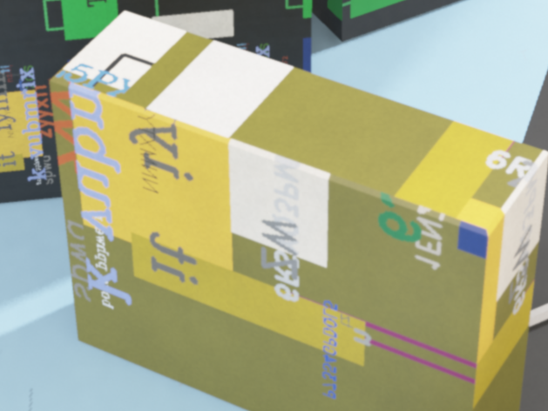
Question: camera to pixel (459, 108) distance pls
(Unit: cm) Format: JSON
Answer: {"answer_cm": 46.7}

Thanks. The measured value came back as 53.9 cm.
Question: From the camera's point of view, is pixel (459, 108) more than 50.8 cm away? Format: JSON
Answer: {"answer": true}

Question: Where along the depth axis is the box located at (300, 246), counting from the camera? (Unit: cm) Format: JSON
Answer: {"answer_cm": 40.6}

